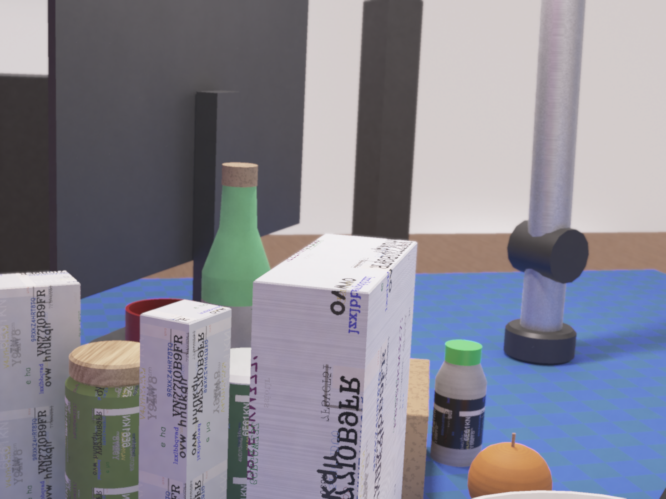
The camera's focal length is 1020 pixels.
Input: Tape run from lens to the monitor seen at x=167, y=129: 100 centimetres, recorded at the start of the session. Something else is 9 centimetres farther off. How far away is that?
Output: 109 centimetres
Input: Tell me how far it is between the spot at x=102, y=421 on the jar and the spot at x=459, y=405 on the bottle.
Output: approximately 29.5 centimetres
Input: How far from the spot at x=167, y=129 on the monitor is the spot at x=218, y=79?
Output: approximately 11.3 centimetres
